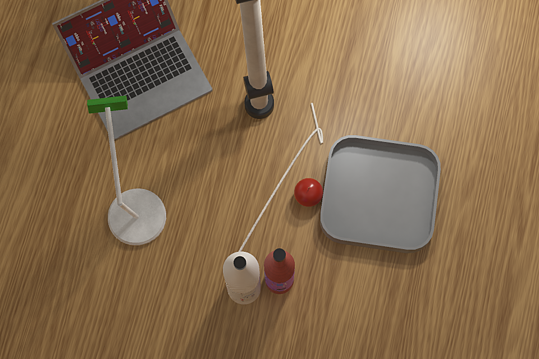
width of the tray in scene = 0.3 m
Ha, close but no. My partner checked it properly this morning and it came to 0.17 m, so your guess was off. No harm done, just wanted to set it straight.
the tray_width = 0.17 m
